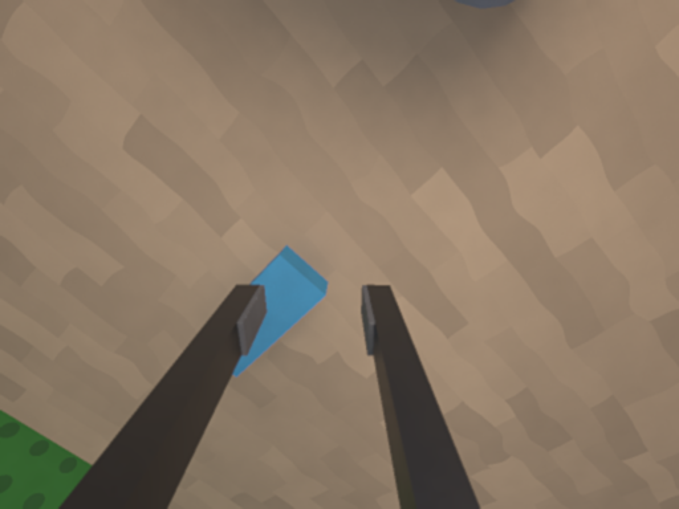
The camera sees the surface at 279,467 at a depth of 239 mm.
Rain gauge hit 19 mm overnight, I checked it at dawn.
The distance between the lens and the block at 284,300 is 161 mm.
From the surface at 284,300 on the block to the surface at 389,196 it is 87 mm.
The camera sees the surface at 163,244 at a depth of 172 mm.
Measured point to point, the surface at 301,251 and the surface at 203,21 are 125 mm apart.
